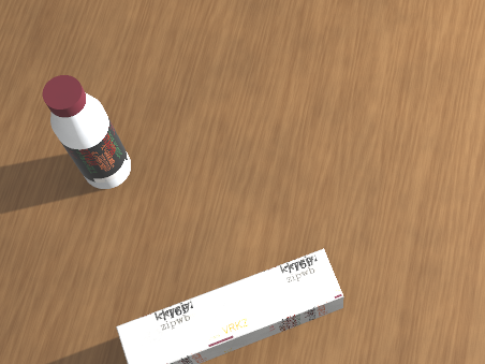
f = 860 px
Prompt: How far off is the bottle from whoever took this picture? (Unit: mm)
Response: 687 millimetres

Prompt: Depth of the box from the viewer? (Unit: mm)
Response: 701 millimetres

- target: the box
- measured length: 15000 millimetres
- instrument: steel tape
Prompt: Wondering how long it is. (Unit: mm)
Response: I think there's been a mix-up: it looks like 179 millimetres, not 15000 millimetres.

